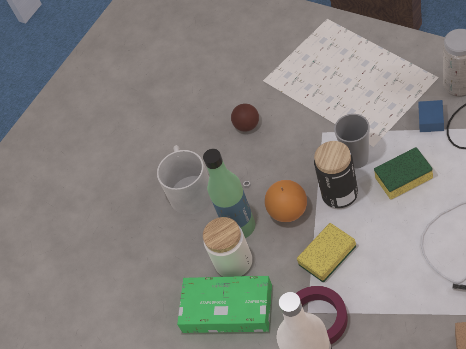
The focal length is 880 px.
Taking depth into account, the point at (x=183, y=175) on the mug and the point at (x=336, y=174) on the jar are 0.34 metres apart.
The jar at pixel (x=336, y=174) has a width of 0.07 metres.
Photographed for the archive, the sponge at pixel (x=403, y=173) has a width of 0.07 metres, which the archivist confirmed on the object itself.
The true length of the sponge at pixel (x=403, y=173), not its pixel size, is 0.1 metres.
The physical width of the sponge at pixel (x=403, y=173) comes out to 0.07 metres.
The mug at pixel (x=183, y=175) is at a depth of 1.82 metres.
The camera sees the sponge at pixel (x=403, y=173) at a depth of 1.71 metres.
